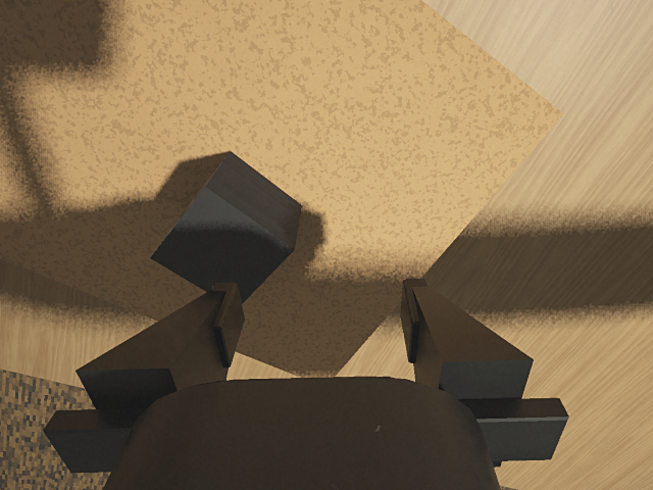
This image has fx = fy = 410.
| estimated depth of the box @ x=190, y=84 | 17 cm |
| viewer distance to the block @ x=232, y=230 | 15.9 cm |
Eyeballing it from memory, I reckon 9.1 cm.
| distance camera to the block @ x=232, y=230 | 15.9 cm |
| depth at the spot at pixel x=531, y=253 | 28.4 cm |
